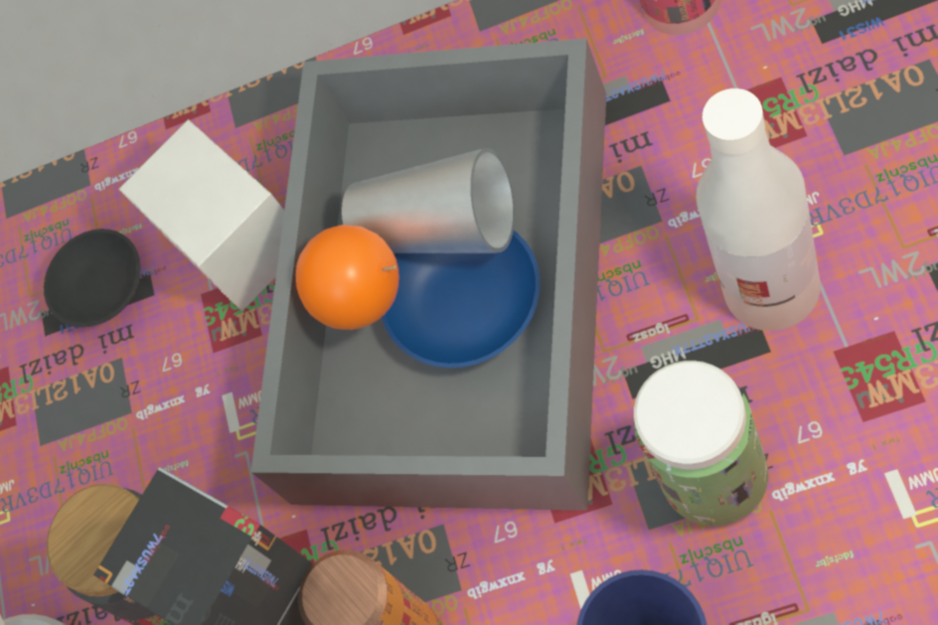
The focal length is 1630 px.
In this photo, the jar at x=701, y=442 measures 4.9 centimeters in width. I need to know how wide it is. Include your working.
Real span ≈ 4.9 cm (given)
Answer: 4.9 cm
